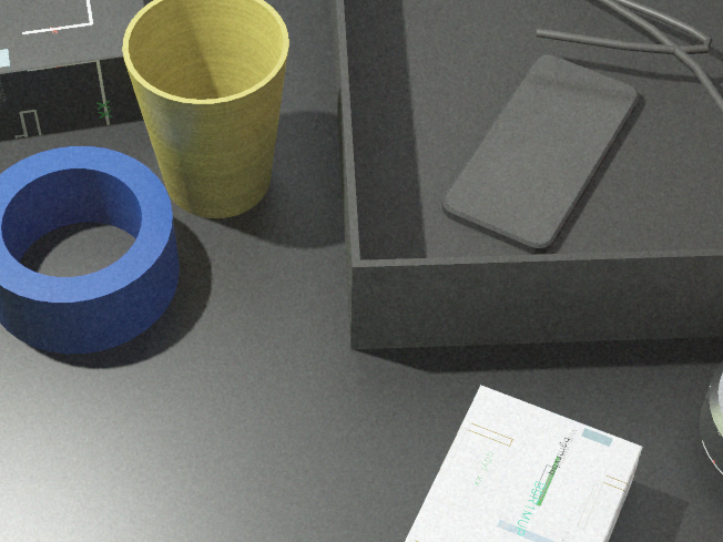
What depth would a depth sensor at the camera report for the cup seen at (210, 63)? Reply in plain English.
Relative to the camera, the cup seen at (210, 63) sits at a depth of 36.3 inches.
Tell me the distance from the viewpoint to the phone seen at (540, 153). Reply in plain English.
Relative to the camera, the phone seen at (540, 153) sits at a depth of 37.4 inches.
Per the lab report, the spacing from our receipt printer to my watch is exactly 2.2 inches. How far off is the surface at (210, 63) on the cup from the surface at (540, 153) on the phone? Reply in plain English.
From the surface at (540, 153) on the phone to the surface at (210, 63) on the cup it is 8 inches.
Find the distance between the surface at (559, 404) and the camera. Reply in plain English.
The surface at (559, 404) sits 33.7 inches from the camera.
